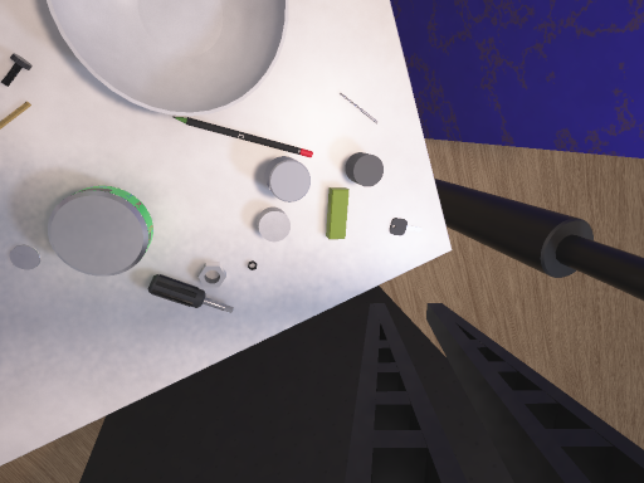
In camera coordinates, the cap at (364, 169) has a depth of 393 mm.
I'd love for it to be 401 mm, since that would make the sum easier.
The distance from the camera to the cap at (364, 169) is 393 mm.
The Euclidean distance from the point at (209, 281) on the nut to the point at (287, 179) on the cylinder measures 149 mm.
